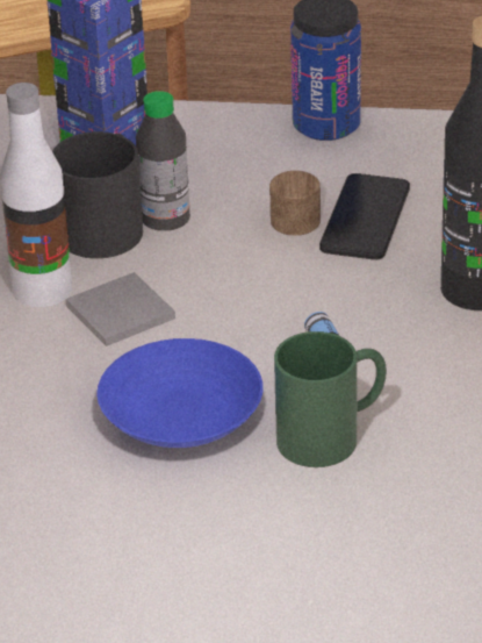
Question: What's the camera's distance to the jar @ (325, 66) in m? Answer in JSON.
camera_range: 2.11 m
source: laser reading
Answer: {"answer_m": 2.11}

